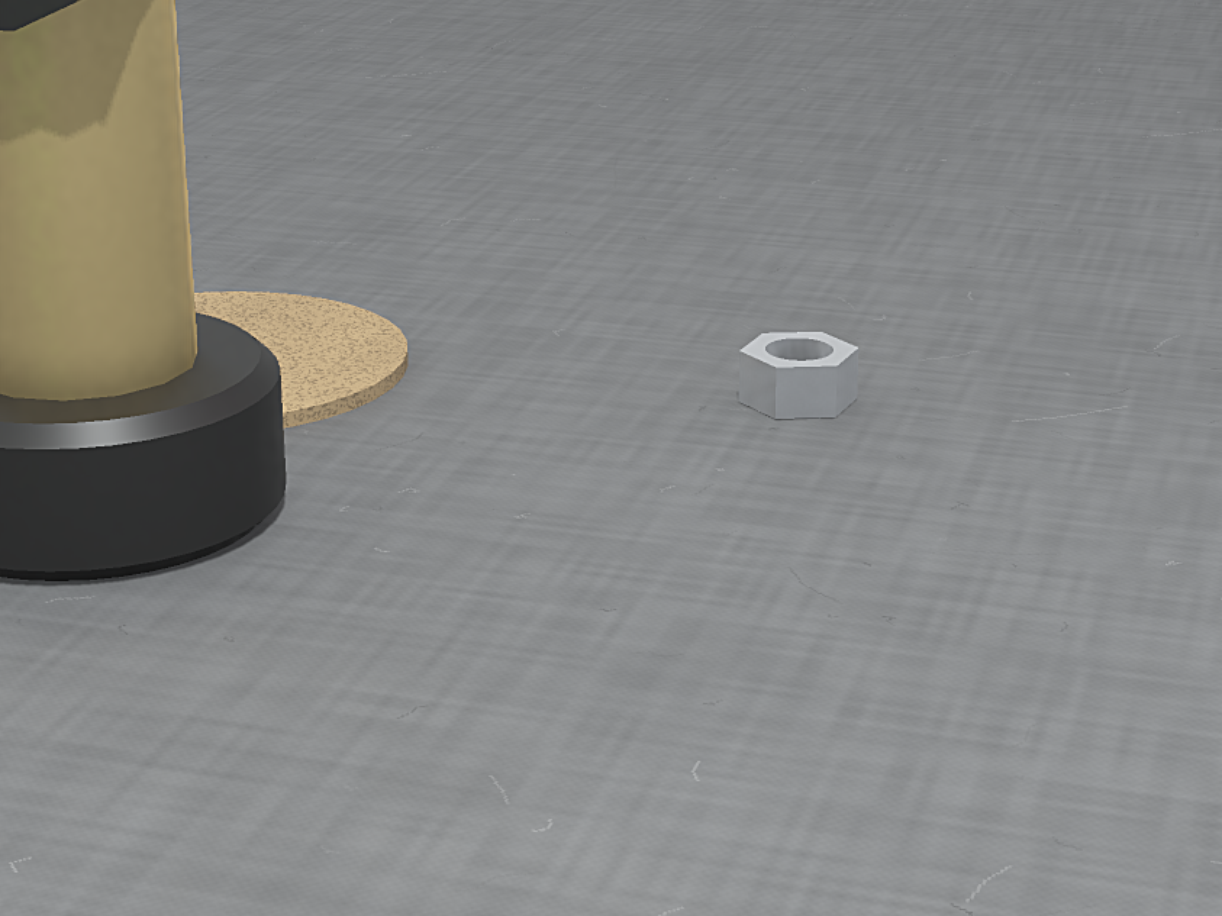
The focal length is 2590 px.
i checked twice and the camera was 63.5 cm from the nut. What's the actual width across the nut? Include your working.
Distance from the camera = 63.5 cm, as given
Edge pixels: (740, 376), (857, 376)
Apparent size = 857 − 740 = 117 px
Physical size = distance from the camera × apparent size ÷ focal length = 63.5 × 117 ÷ 2590 = 2.9 cm
